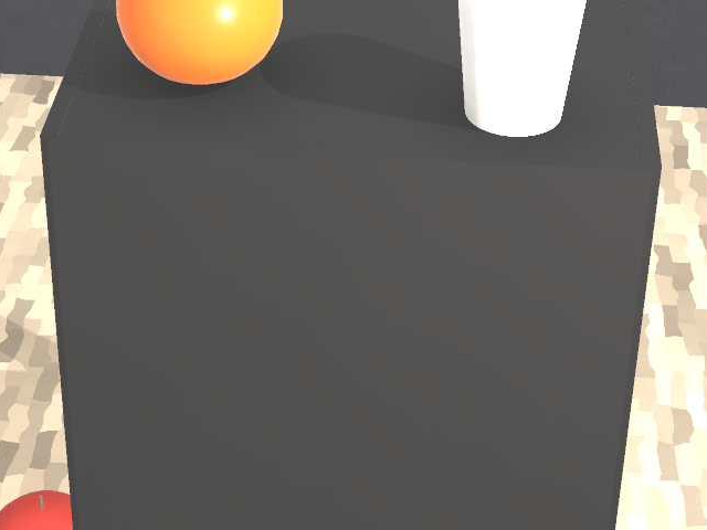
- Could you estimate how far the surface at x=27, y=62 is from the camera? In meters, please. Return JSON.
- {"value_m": 3.893}
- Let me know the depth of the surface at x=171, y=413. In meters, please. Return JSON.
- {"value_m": 0.965}
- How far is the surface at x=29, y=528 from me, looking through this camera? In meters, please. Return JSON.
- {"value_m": 1.257}
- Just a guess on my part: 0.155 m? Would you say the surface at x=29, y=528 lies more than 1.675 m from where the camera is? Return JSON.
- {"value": false}
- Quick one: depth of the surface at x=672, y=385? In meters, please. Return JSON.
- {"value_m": 1.517}
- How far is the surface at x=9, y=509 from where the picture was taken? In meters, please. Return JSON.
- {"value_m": 1.276}
